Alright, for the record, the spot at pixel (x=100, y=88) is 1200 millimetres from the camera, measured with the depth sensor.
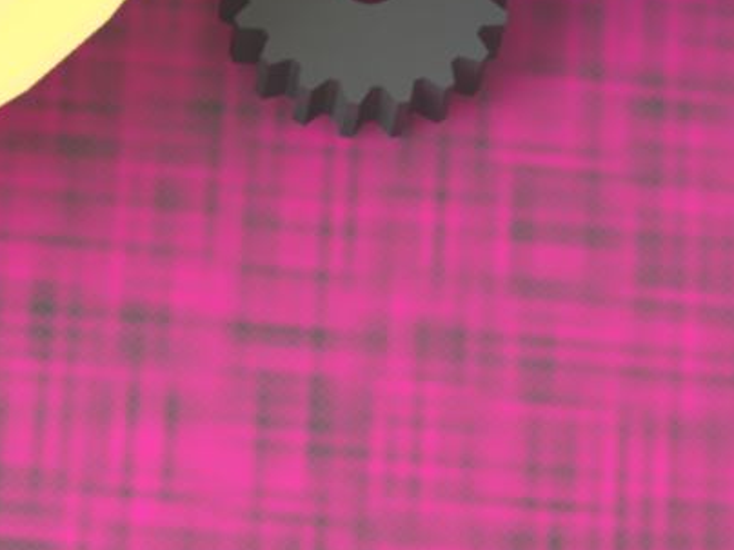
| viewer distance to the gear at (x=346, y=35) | 1194 millimetres |
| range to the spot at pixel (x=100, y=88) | 1200 millimetres |
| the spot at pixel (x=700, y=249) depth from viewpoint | 1198 millimetres |
